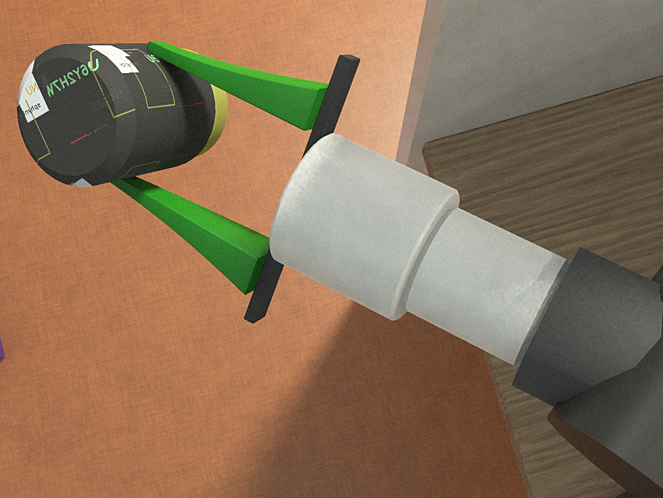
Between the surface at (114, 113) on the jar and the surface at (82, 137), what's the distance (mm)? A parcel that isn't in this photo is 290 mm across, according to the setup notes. The Euclidean distance from the surface at (114, 113) on the jar to the surface at (82, 137) measures 21 mm.
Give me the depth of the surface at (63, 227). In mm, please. The distance from the camera to the surface at (63, 227) is 1502 mm.
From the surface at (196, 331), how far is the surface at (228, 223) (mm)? From the surface at (196, 331) to the surface at (228, 223) it is 1027 mm.
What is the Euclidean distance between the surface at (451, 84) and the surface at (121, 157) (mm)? Going straight from the surface at (451, 84) to the surface at (121, 157) covers 224 mm.
